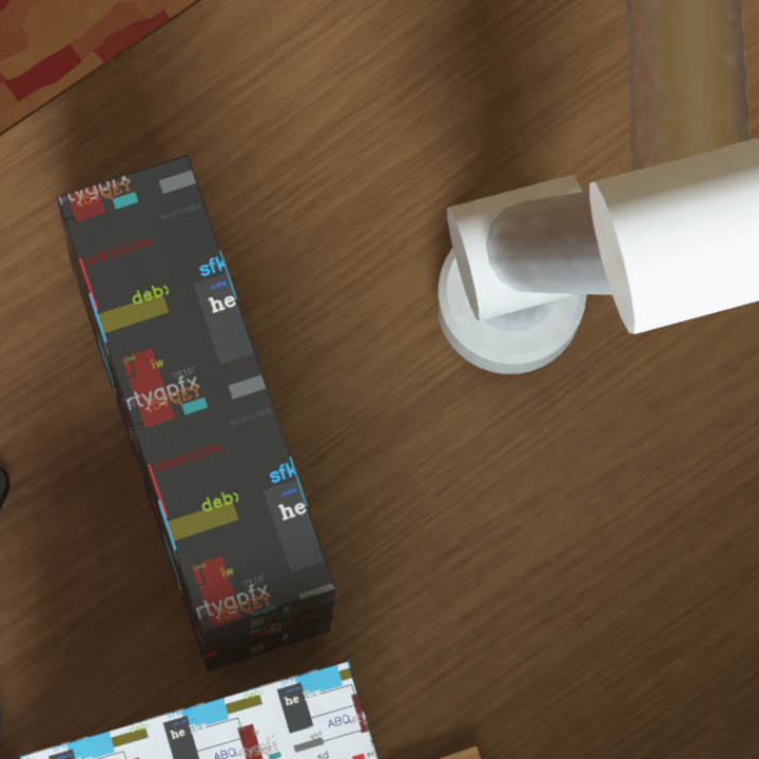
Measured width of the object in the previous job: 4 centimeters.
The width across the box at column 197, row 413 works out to 7 centimeters.
